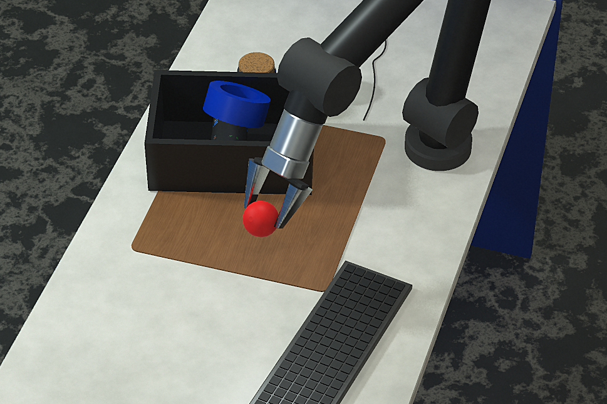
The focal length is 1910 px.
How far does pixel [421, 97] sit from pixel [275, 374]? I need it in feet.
About 2.1 ft.
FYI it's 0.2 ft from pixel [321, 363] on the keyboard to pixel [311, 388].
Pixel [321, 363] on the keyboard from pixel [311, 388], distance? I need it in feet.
0.2 ft.
